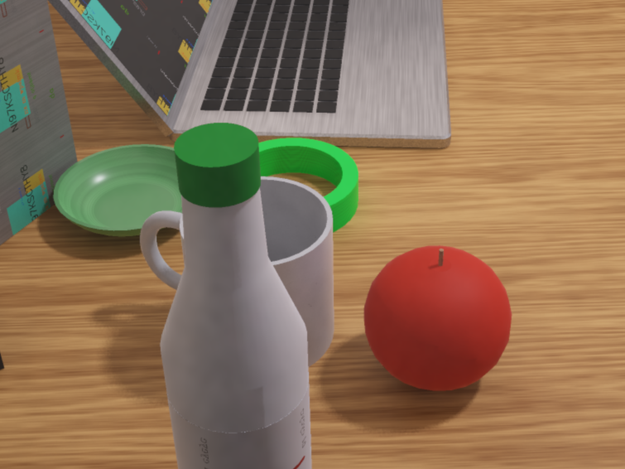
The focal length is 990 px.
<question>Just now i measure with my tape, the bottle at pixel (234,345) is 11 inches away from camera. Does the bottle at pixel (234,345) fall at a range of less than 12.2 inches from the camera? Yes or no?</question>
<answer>yes</answer>
